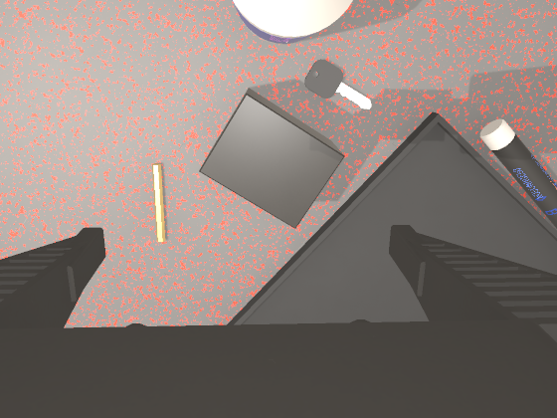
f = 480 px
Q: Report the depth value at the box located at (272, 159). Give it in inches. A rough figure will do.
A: 11 inches
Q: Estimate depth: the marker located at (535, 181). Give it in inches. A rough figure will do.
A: 13 inches
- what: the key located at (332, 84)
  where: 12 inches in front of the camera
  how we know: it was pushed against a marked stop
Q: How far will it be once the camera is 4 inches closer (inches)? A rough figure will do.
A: 8 inches
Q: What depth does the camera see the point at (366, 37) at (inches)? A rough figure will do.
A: 12 inches
